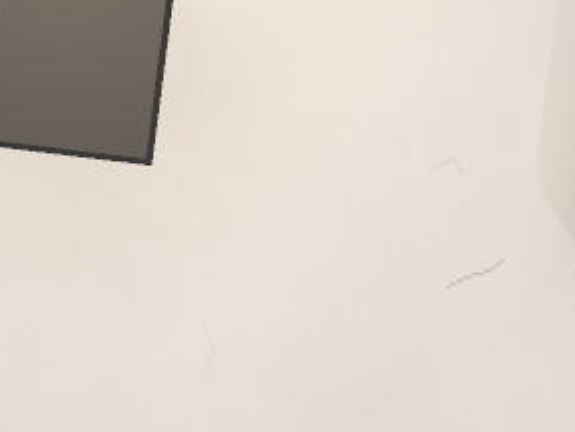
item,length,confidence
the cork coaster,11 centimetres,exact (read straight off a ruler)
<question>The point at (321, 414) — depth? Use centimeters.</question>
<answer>25.9</answer>
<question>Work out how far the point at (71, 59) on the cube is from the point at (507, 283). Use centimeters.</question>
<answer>9.5</answer>
